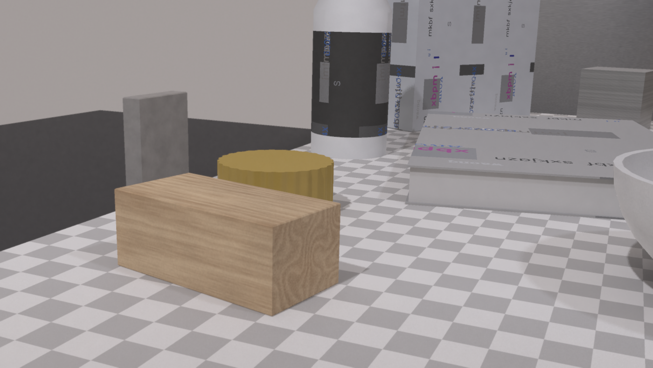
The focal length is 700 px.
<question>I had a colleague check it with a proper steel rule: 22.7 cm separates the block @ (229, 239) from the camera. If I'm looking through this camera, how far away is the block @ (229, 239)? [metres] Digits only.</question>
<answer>0.227</answer>
